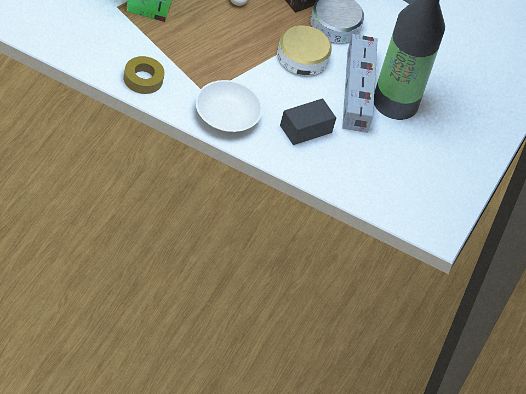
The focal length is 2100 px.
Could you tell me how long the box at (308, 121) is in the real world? About 0.08 metres, I think.
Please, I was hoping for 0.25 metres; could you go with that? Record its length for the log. 0.08 metres.
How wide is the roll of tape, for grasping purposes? Close to 0.06 metres.
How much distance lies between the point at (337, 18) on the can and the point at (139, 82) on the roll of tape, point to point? Looks like 0.36 metres.
